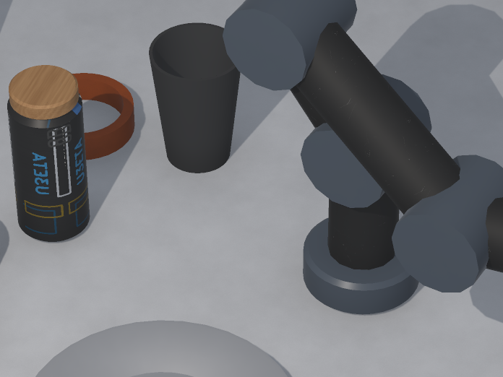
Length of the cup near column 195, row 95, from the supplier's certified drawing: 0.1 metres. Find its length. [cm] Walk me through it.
Physical size = 10.0 cm, as given
So the length is 10.0 cm.
